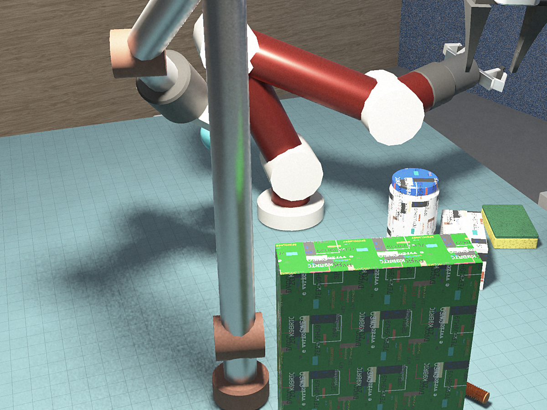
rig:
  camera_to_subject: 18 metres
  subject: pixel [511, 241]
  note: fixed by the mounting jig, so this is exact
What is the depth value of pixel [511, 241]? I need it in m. I think there's been a mix-up: it looks like 1.246 metres, not 18 metres.
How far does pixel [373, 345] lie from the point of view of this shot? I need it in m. I'd say 0.778 metres.
